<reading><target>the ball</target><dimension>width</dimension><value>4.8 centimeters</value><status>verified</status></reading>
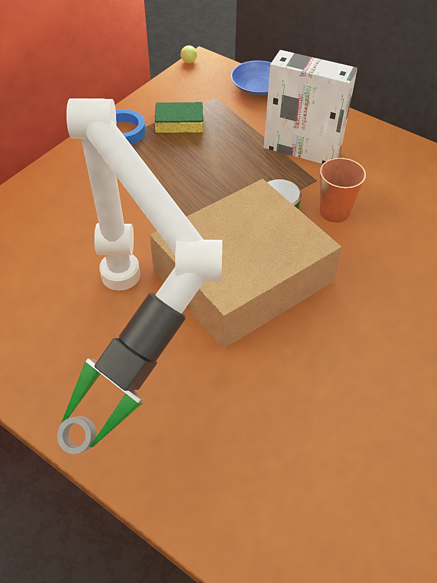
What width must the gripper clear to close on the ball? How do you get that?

Real size = 4.8 cm (your figure)
There's nothing to calculate: the width is 4.8 cm.
